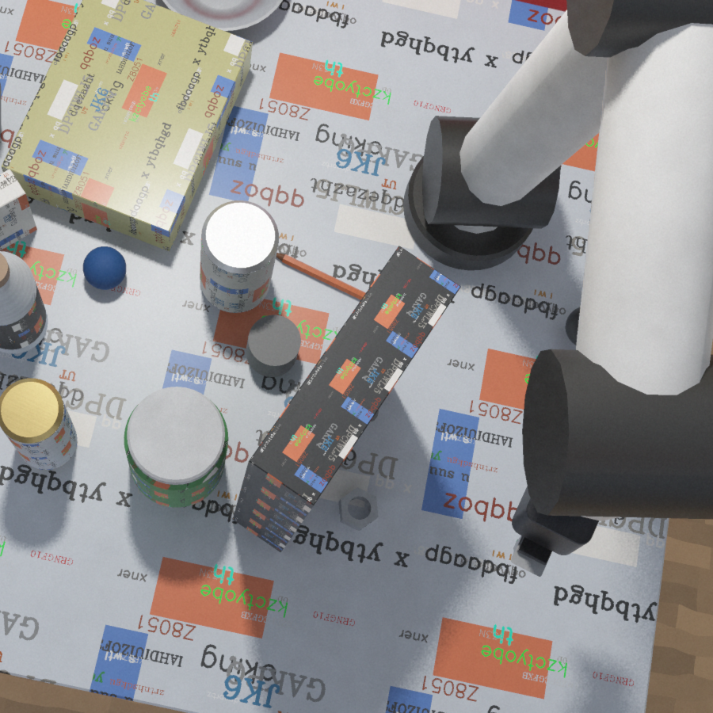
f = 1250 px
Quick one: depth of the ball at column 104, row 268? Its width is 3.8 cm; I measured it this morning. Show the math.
Physical span ~ 3.8 cm, as given
Edge pixels: (89, 252), (119, 283)
Span in the image = sqrt((119 - 89)**2 + (283 - 252)**2) = 43 px
Distance from the camera = focal length * physical span / span in the image = 1250 * 3.8 / 43 = 110.5 cm
